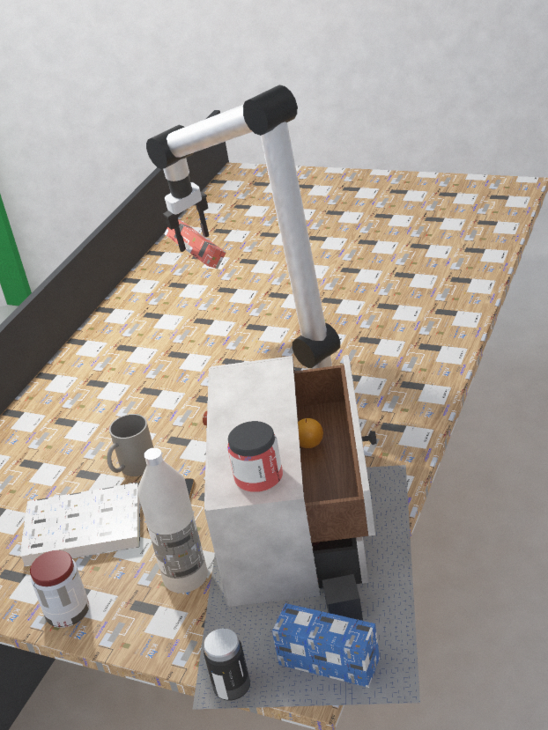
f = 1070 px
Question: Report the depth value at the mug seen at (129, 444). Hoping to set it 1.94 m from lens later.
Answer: 2.26 m

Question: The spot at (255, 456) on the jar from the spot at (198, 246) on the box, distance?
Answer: 0.75 m

